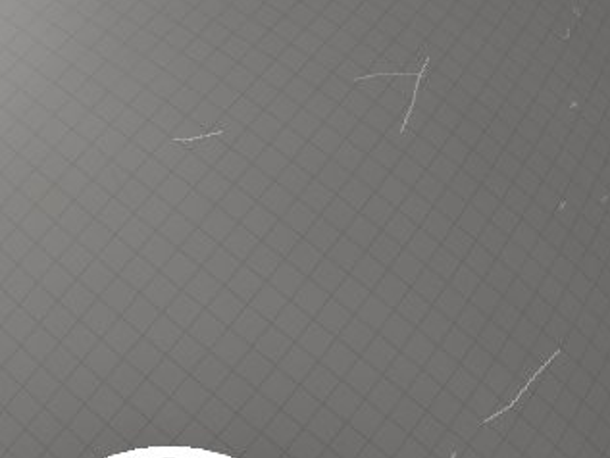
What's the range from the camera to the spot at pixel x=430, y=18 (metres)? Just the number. 0.22
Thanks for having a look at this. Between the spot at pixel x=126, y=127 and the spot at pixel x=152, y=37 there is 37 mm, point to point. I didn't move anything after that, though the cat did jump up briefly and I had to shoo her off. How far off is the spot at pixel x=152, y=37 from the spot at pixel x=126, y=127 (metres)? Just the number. 0.037
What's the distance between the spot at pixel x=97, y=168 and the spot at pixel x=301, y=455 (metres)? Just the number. 0.11
